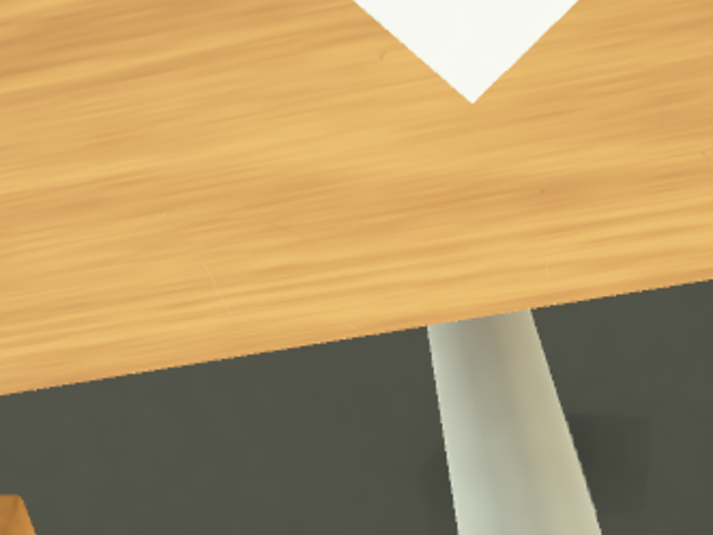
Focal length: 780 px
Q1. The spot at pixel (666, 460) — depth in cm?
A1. 170.3

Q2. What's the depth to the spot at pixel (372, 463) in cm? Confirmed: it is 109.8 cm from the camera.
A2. 109.8

